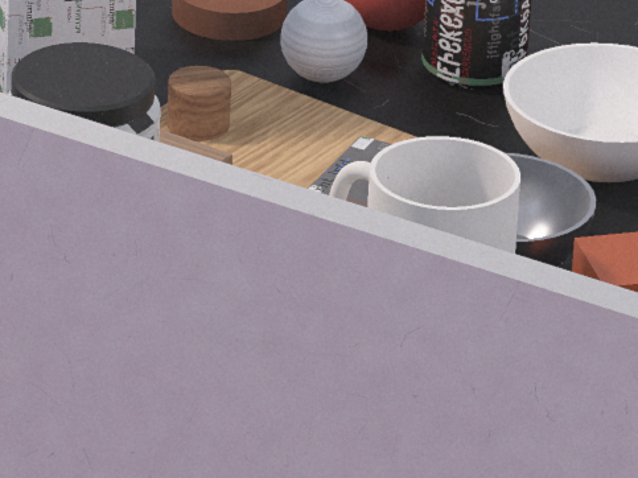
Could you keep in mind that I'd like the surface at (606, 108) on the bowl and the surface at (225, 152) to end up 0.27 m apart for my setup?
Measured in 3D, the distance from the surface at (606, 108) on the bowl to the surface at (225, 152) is 0.29 m.
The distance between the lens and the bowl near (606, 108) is 3.74 m.
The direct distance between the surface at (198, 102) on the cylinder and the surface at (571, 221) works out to 0.25 m.
